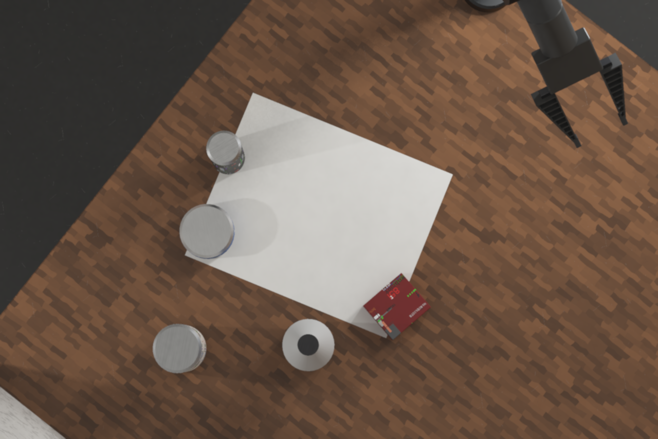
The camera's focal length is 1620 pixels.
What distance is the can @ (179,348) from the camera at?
8 feet

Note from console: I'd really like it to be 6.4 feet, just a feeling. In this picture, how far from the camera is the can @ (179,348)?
8 feet

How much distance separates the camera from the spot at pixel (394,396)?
8.3 feet

